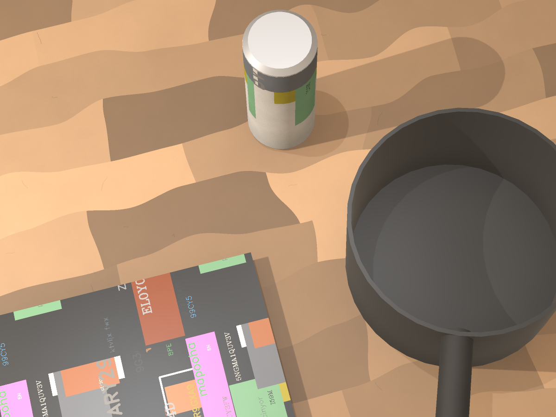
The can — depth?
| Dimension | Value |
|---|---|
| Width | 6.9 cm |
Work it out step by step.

Real size = 6.9 cm (given)
Endpoints: (244, 79), (316, 79)
Apparent size = 316 − 244 = 72 px
Focal length ≈ 1300 px
Distance = focal length × real size ÷ apparent size = 1300 × 6.9 ÷ 72 = 124.6 cm
